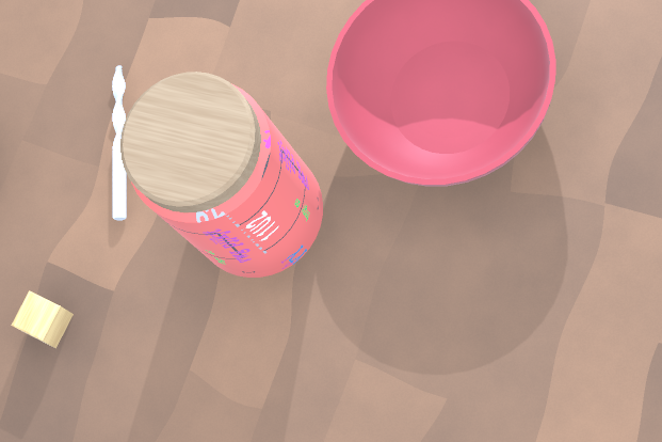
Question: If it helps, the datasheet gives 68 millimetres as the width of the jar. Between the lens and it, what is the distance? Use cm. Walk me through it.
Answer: Actual size ≈ 6.8 cm (your figure)
Edges: (172, 225), (273, 124)
Apparent size = √((273 − 172)² + (225 − 124)²) = 143 px
Focal length ≈ 1760 px
Distance = focal length × actual size / apparent size = 1760 × 6.8 / 143 = 83.7 cm
